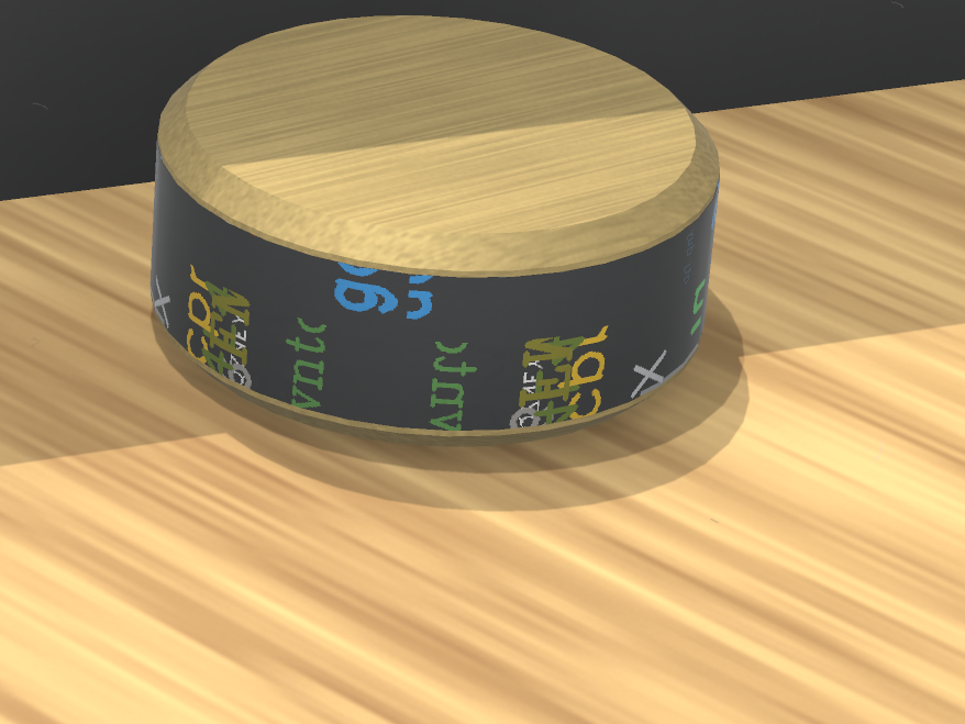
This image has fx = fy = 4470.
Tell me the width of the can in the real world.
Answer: 3.3 in
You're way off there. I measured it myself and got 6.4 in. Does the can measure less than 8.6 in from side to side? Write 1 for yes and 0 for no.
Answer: 1
